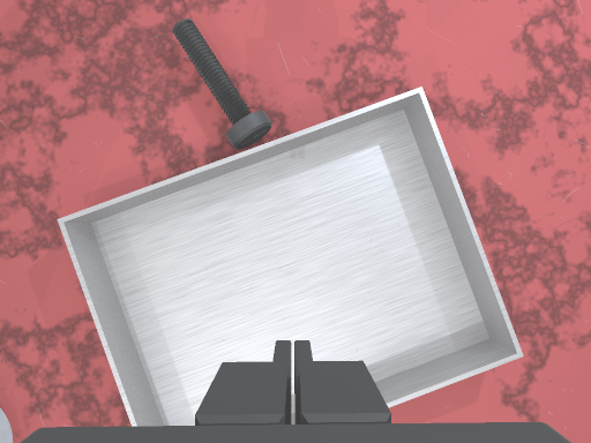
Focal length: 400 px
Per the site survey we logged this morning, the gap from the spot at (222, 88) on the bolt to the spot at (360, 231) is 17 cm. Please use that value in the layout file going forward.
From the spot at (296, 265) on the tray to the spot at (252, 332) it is 7 cm.
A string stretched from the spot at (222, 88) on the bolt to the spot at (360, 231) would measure 17 cm.
